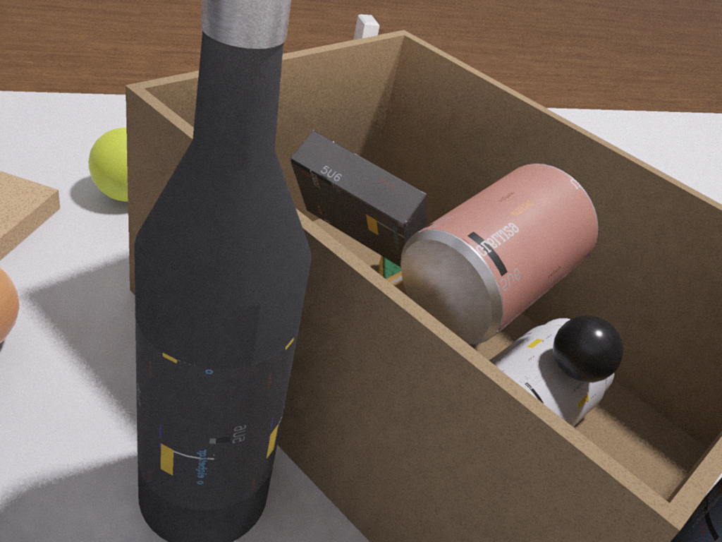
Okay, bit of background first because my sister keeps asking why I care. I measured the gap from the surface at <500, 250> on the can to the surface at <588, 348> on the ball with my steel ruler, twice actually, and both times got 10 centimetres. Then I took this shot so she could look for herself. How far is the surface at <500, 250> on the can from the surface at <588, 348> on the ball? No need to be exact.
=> 10 centimetres
